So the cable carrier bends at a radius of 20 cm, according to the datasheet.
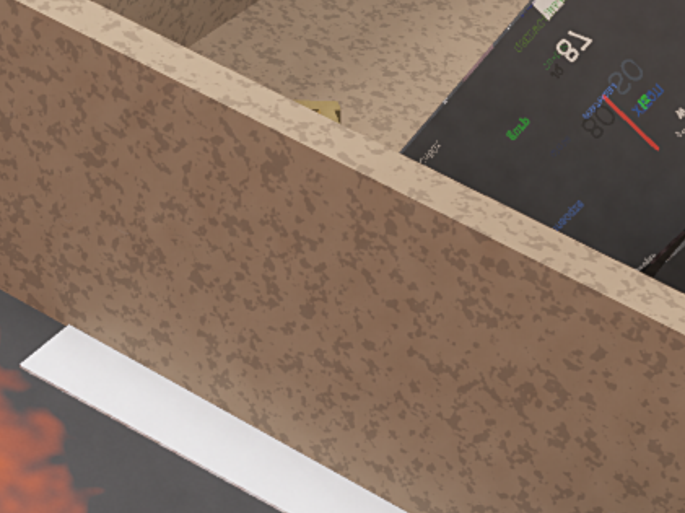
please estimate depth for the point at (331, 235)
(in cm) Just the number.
41.3

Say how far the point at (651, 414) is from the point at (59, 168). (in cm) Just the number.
14

